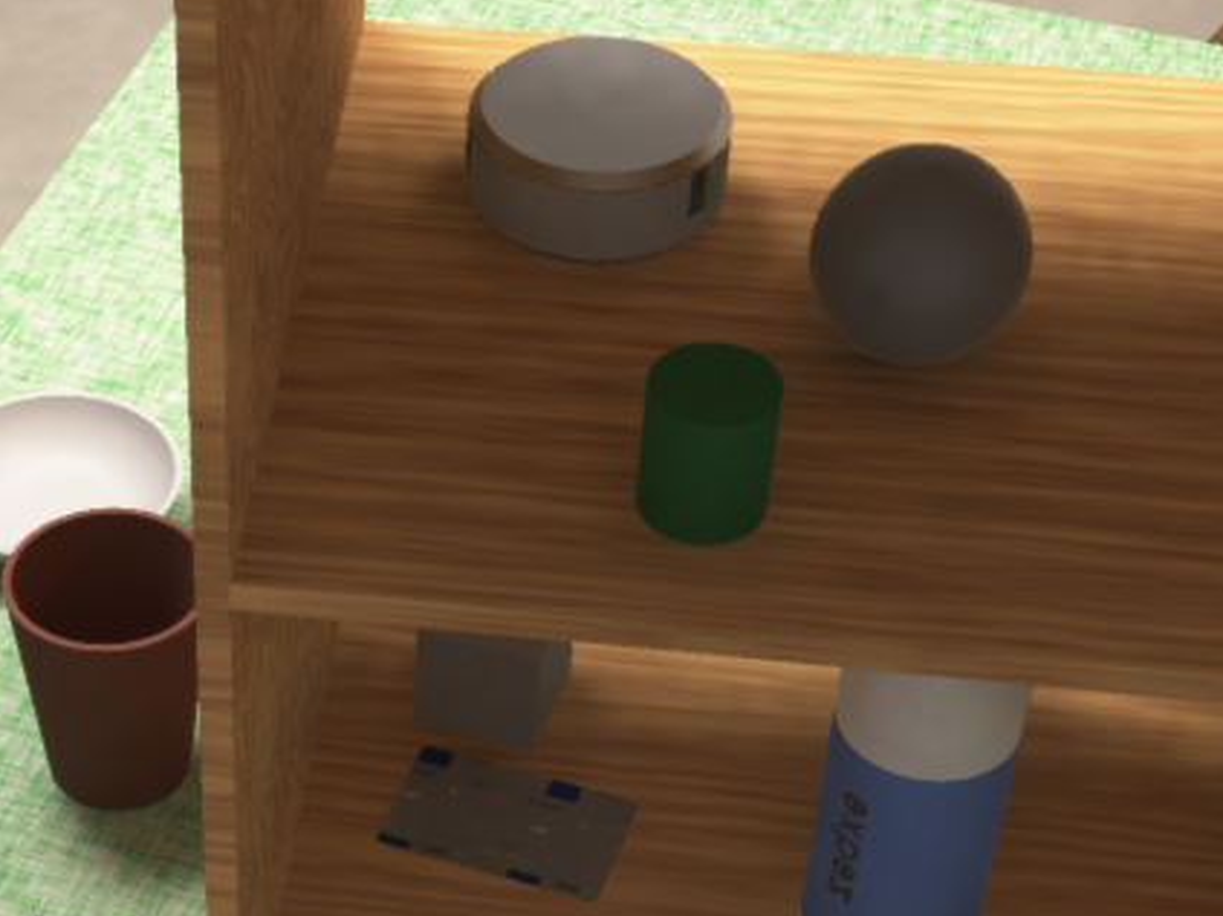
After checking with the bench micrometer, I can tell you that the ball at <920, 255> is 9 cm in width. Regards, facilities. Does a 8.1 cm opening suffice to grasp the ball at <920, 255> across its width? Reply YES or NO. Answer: NO
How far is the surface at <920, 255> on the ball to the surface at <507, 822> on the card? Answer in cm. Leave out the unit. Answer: 43.6
